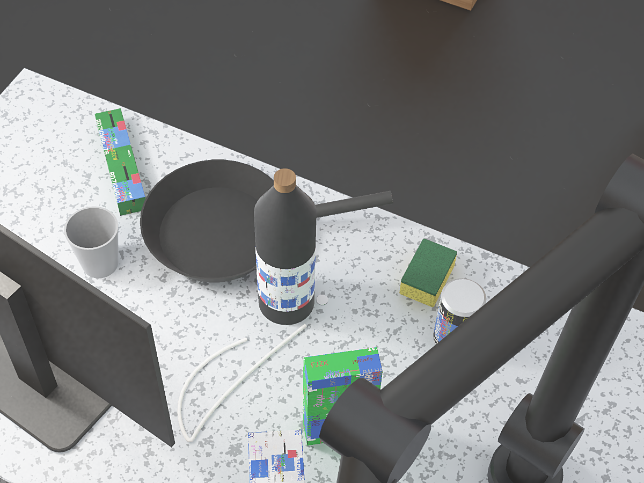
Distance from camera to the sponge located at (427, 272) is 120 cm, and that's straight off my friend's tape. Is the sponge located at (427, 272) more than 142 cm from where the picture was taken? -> no
